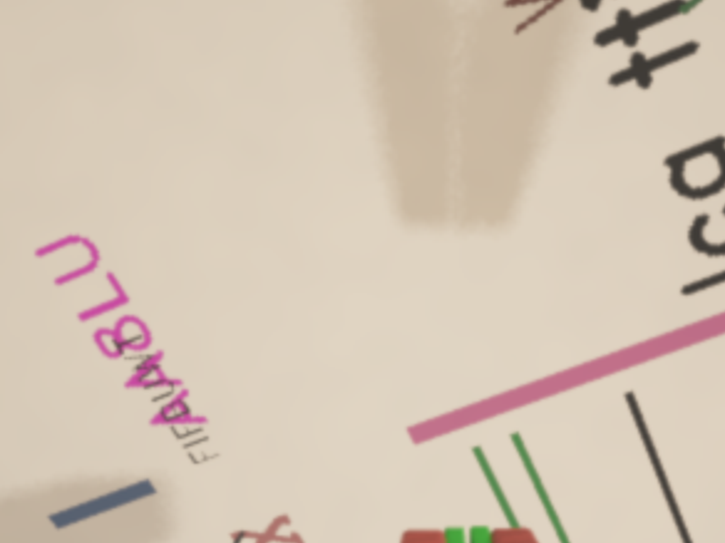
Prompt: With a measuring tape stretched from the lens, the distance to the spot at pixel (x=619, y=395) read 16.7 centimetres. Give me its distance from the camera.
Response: 16.7 centimetres

